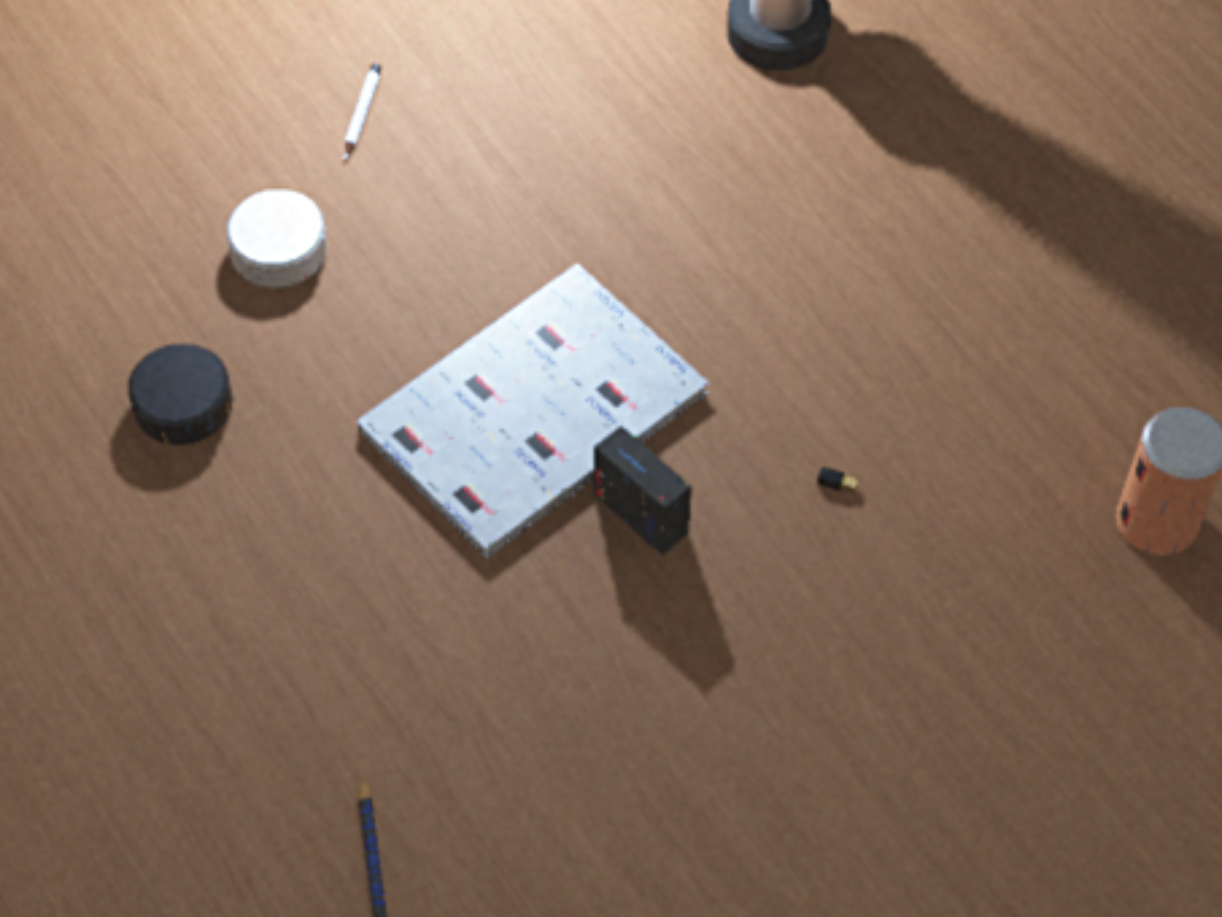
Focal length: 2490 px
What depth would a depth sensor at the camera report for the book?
6.8 ft.
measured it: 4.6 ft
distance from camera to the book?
4.6 ft.
